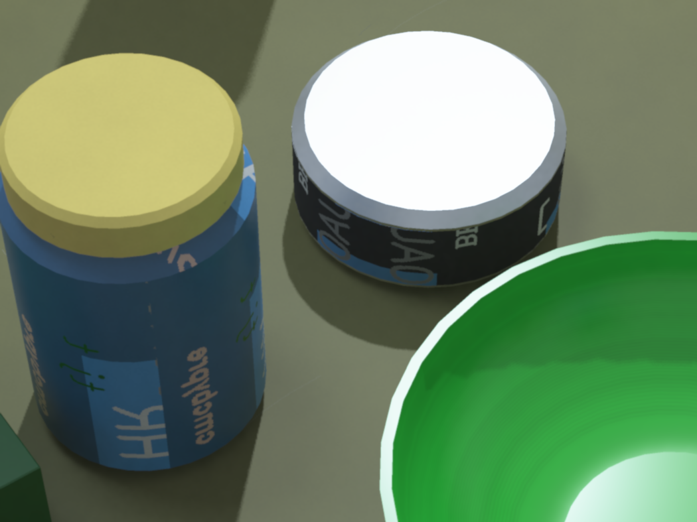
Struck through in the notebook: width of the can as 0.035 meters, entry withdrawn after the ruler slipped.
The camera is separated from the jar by 0.515 meters.
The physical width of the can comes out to 0.083 meters.
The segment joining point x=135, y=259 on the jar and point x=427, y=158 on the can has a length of 0.131 meters.
